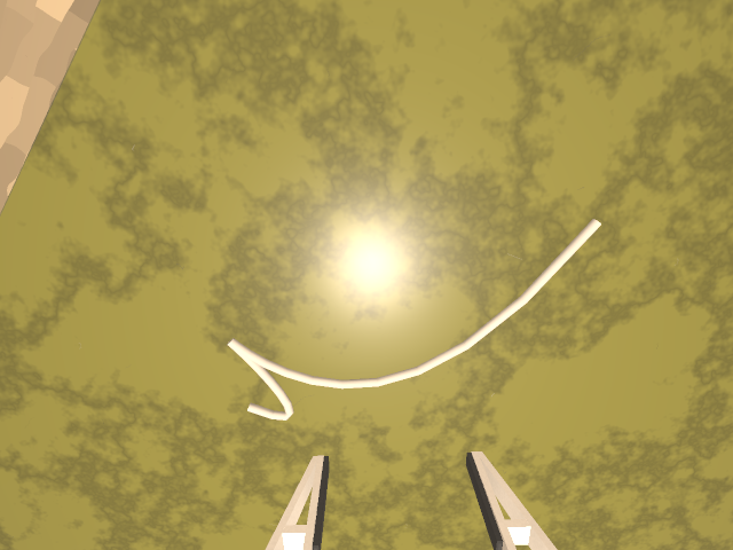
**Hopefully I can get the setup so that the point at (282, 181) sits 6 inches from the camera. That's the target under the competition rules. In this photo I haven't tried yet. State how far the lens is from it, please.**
8.8 inches

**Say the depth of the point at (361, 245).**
9.3 inches

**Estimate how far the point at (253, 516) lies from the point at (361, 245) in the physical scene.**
9.6 inches

